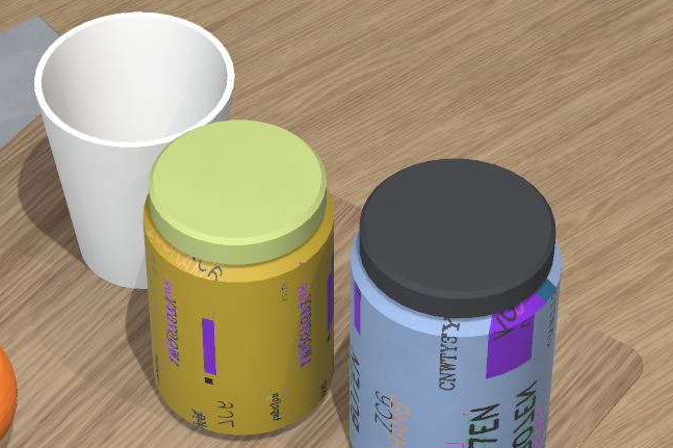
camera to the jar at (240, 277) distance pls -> 107.1 centimetres
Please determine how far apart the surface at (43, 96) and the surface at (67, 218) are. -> 10.3 centimetres
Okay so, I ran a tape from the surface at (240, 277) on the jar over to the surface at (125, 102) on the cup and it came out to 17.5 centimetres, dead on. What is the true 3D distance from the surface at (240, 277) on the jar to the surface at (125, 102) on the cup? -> 17.5 centimetres
